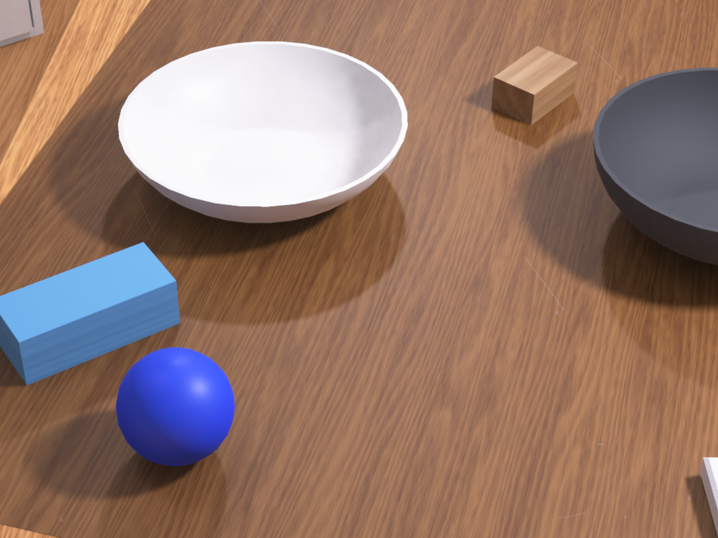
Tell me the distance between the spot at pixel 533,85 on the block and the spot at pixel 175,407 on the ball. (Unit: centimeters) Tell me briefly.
36.7 centimetres or so.

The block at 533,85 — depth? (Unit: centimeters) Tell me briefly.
It's about 94.9 centimetres away.

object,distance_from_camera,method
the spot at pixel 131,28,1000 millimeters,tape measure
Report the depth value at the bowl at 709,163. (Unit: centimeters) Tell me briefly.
That's 87.9 centimetres.

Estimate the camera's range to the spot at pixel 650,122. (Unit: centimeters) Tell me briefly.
That's 87.4 centimetres.

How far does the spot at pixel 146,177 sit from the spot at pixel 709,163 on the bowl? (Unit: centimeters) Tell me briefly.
It comes to 32.5 centimetres.

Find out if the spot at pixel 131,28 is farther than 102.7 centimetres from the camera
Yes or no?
no

